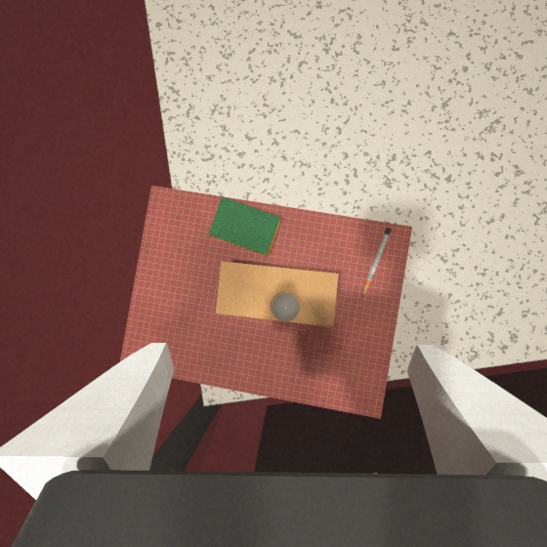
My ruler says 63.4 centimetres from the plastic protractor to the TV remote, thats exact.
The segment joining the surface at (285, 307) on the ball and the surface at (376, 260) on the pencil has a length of 19.6 centimetres.
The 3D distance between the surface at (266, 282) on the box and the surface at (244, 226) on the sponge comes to 10.4 centimetres.
